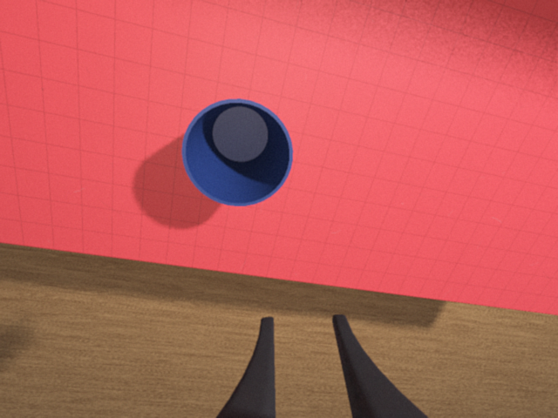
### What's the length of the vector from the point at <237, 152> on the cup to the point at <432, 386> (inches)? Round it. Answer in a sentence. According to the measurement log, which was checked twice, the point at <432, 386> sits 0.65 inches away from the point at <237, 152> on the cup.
Roughly 71 inches. The 0.65 inches figure must have the wrong number or unit.

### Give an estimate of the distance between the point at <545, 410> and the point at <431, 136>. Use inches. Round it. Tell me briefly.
Just about 92 inches.

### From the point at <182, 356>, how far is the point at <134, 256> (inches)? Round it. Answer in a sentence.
The distance is about 46 inches.

